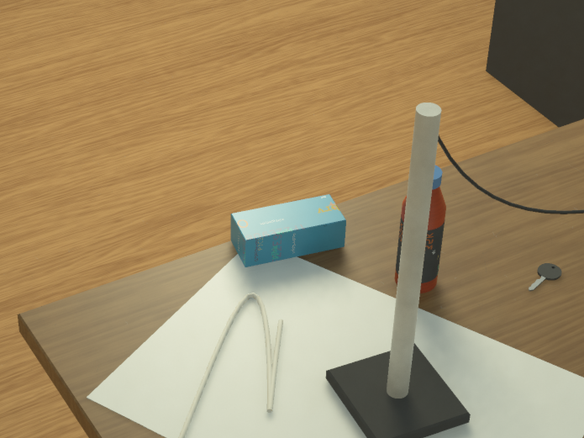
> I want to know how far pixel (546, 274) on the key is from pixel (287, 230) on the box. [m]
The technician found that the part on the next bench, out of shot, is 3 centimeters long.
0.3 m
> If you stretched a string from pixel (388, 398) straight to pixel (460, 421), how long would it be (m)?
0.07 m
